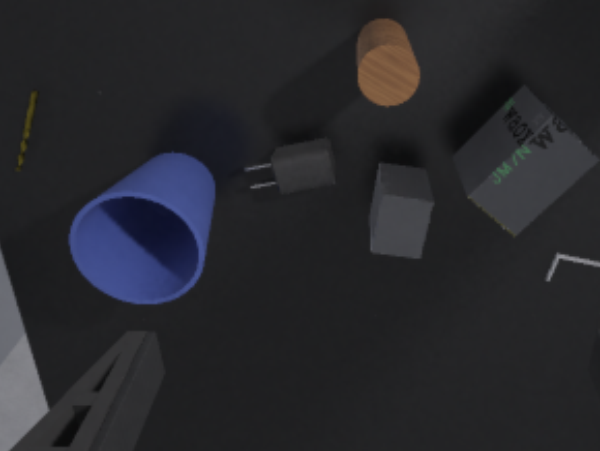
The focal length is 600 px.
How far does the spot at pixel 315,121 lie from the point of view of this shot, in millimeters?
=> The range from the camera to the spot at pixel 315,121 is 385 millimeters.
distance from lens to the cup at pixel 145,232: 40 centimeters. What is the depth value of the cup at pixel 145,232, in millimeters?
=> In camera coordinates, the cup at pixel 145,232 has a depth of 400 millimeters.
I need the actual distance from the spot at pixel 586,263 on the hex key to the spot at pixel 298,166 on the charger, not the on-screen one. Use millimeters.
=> Going straight from the spot at pixel 586,263 on the hex key to the spot at pixel 298,166 on the charger covers 221 millimeters.
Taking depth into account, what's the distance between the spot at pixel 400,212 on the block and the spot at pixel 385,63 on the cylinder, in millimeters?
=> The direct distance between the spot at pixel 400,212 on the block and the spot at pixel 385,63 on the cylinder works out to 98 millimeters.
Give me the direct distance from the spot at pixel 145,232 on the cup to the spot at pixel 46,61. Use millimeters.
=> The 3D distance between the spot at pixel 145,232 on the cup and the spot at pixel 46,61 comes to 118 millimeters.
